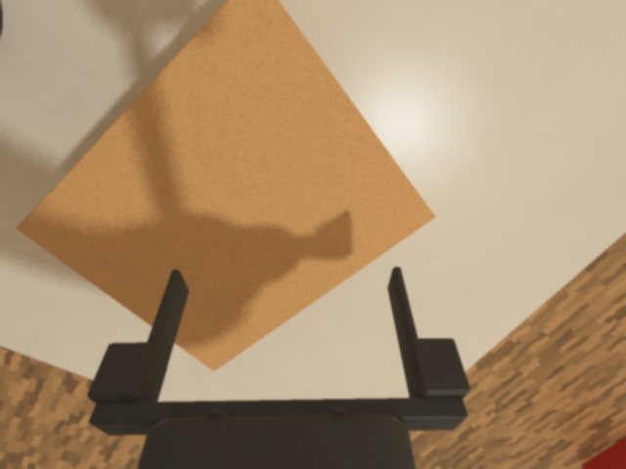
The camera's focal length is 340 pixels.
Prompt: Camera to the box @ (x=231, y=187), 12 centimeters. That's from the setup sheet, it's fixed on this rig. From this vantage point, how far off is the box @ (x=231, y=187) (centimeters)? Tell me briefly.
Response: 12 centimeters.

